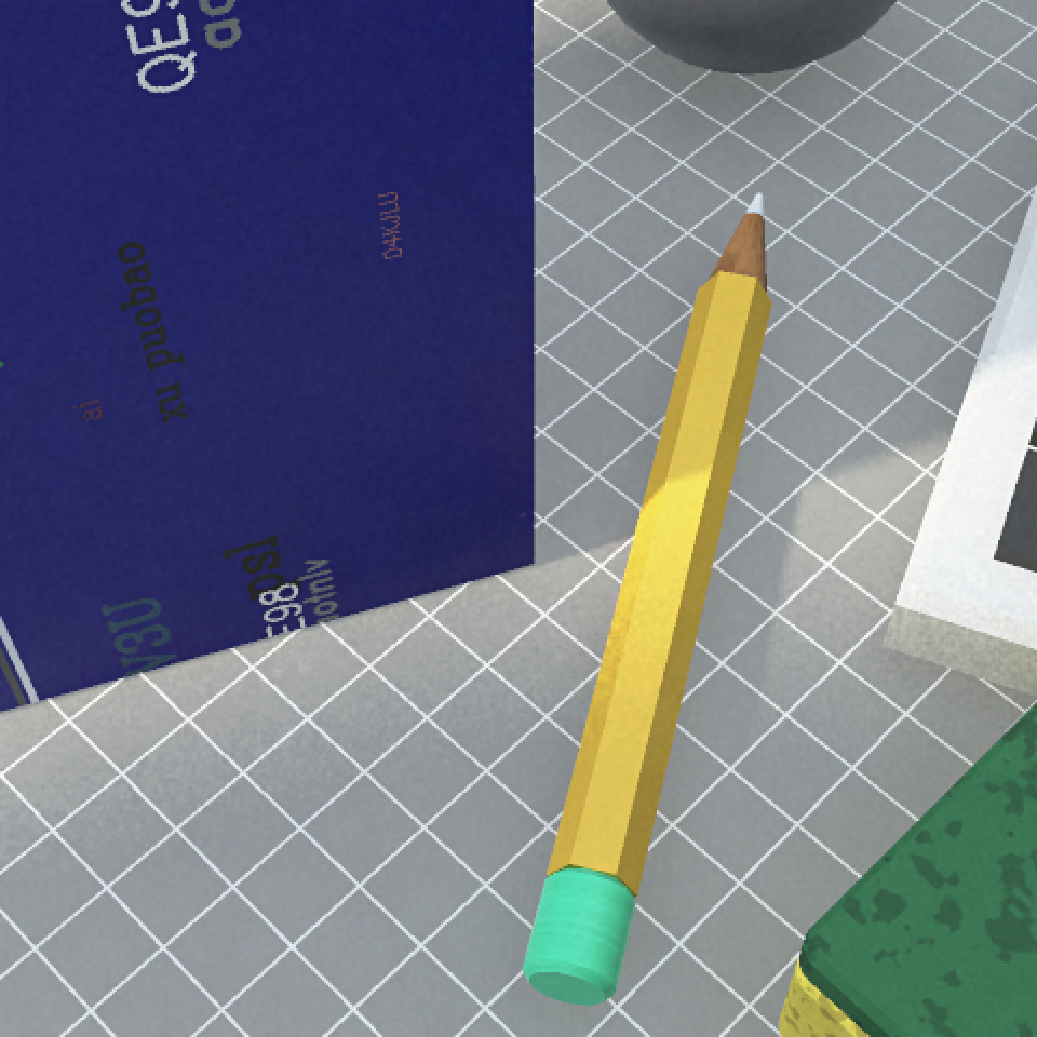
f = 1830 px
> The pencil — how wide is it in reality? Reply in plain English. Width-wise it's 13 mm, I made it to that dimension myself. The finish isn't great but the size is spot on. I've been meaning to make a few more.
13 mm wide.
